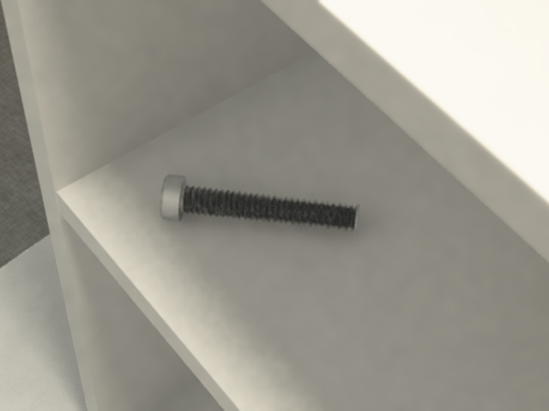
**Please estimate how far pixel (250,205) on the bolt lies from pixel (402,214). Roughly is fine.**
5 centimeters

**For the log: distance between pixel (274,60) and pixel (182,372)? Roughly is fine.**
18 centimeters

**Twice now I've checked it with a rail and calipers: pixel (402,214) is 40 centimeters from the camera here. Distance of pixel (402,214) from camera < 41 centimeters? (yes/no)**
yes

